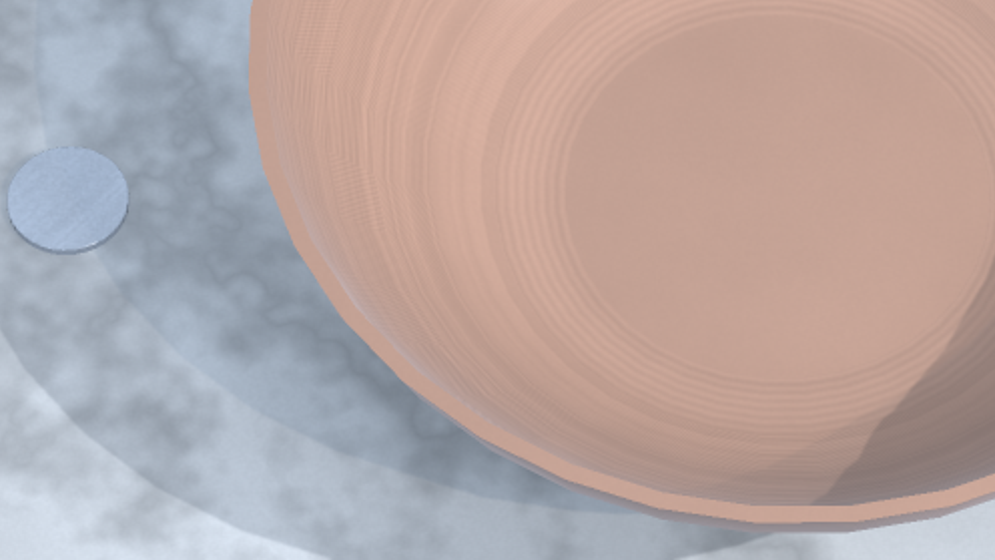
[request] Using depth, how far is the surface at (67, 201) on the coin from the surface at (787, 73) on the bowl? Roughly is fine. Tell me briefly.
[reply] Roughly 13 centimetres in a straight line.
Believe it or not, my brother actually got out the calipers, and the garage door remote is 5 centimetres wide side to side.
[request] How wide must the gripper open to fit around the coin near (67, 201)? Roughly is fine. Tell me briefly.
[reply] I'd estimate 2 centimetres.
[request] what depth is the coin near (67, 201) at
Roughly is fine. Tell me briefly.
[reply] Depth: 98 centimetres.
